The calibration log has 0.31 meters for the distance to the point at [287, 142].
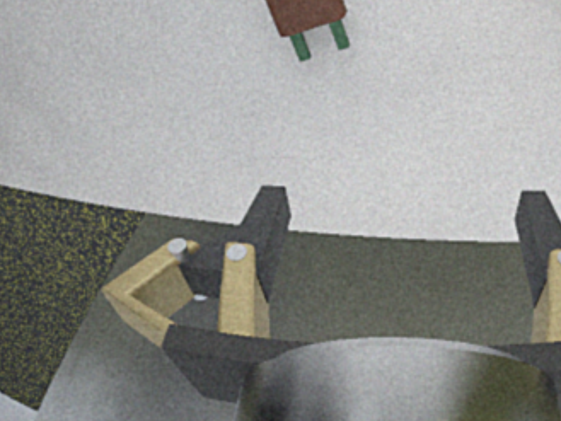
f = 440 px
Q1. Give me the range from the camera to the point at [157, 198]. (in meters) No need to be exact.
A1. 0.38 meters

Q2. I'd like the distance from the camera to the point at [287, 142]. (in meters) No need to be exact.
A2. 0.31 meters

